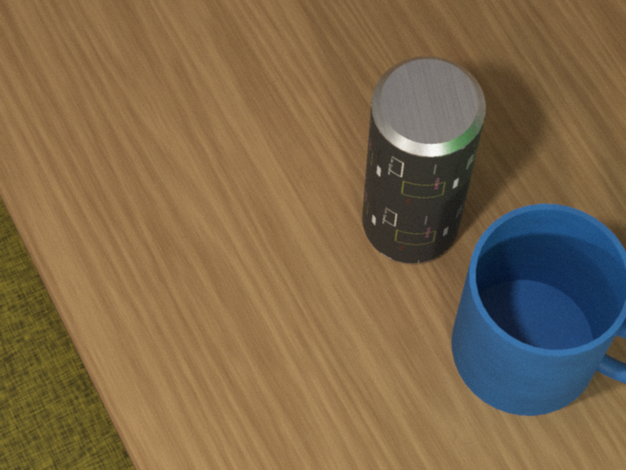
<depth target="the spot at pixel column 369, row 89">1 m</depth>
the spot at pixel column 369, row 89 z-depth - 1 m
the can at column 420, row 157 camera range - 0.805 m
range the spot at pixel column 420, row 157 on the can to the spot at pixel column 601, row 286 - 0.154 m
